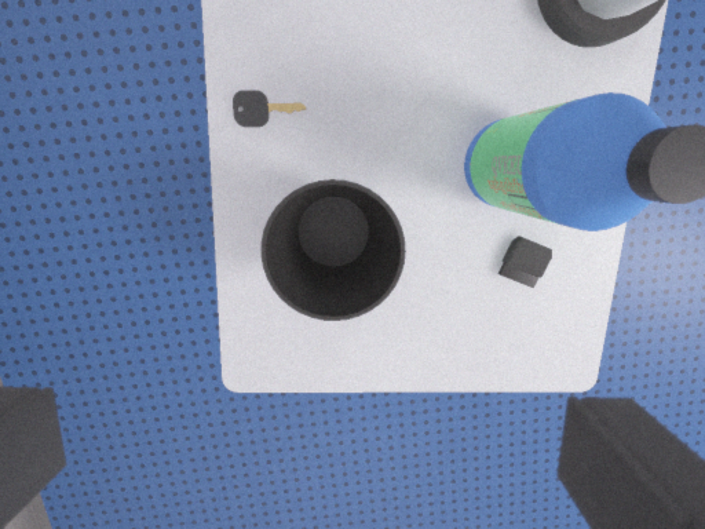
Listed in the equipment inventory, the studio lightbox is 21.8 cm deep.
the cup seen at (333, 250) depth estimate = 32.8 cm
